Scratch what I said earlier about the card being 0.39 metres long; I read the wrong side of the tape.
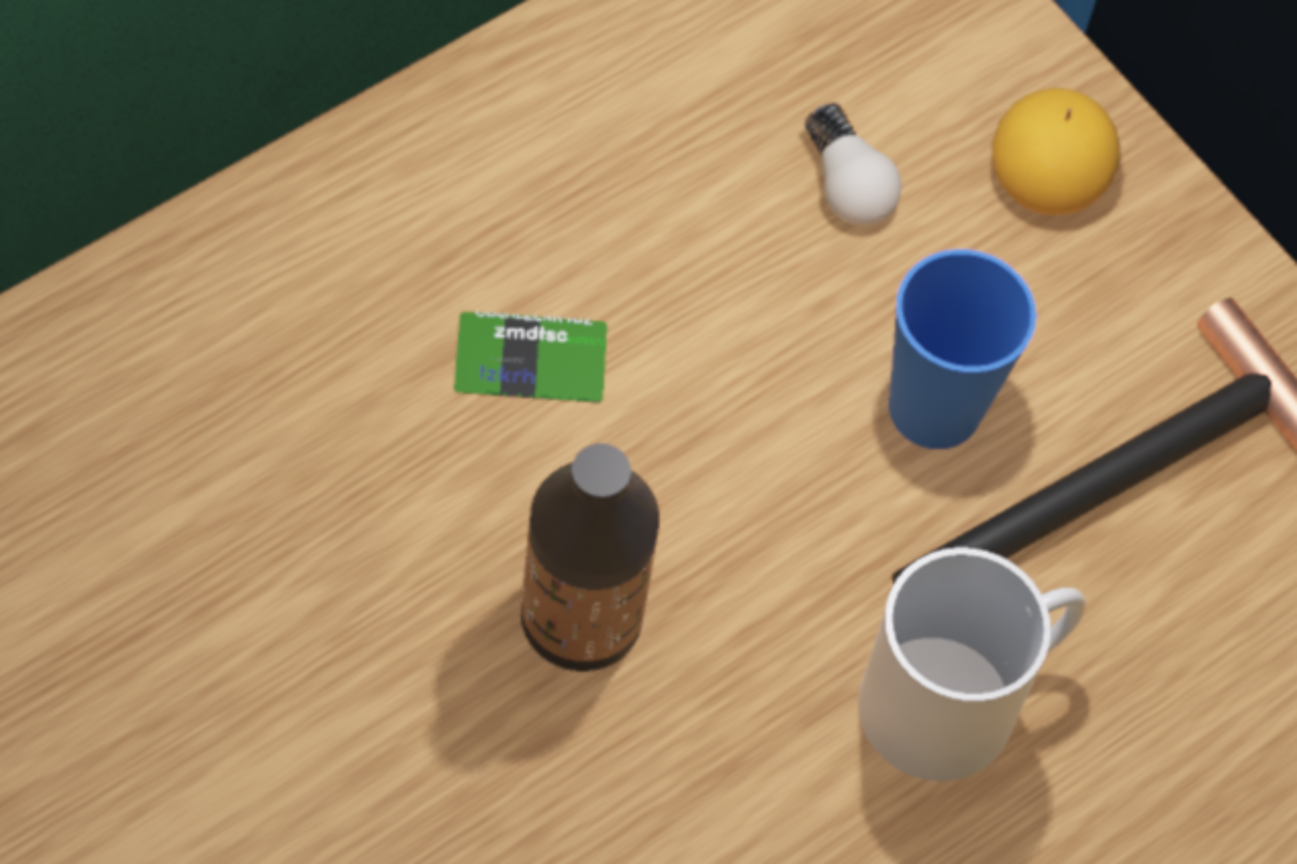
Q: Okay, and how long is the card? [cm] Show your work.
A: Distance ≈ 189.6 cm
Edges: (458, 351), (603, 362)
Apparent span = √((603 − 458)² + (362 − 351)²) = 145 px
Focal length ≈ 3290 px
Actual span = distance × apparent span ÷ focal length = 189.6 × 145 ÷ 3290 = 8.4 cm
